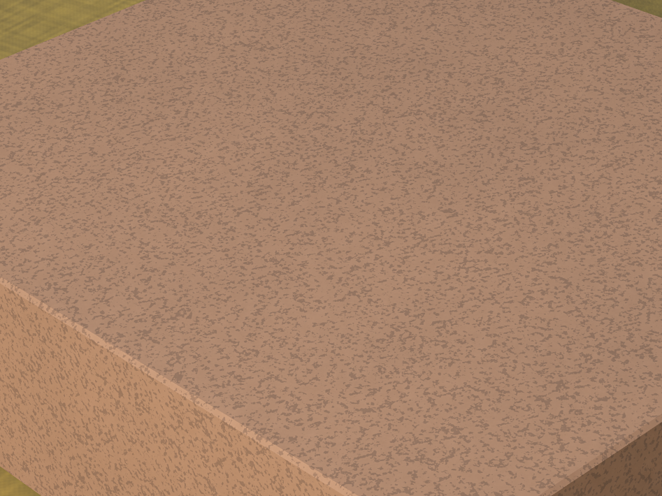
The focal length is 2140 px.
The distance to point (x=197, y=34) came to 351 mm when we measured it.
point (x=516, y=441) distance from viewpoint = 250 mm
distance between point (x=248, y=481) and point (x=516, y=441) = 34 mm
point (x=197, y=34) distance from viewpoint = 351 mm
